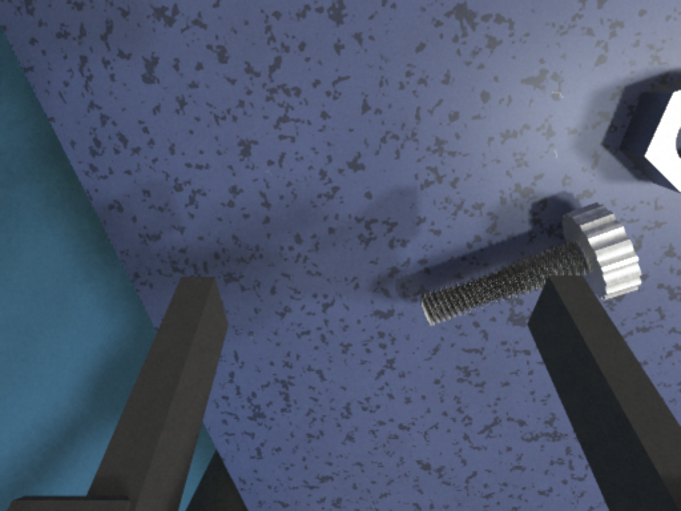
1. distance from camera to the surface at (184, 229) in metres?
0.212 meters.
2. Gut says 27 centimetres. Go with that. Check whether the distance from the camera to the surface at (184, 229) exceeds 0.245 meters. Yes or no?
No.
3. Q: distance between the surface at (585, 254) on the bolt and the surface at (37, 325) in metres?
0.583 meters.
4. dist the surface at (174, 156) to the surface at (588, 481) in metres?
0.29 meters.
